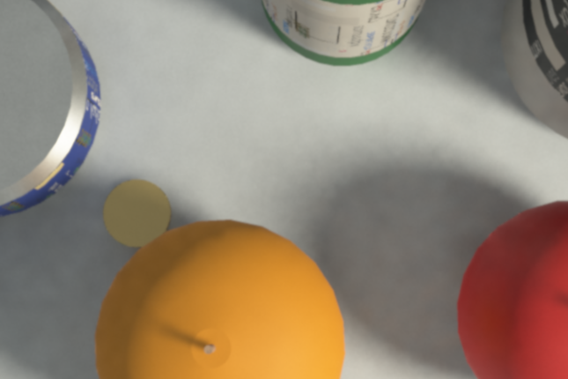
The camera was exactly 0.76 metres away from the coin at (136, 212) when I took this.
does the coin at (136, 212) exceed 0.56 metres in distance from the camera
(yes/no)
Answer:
Yes.
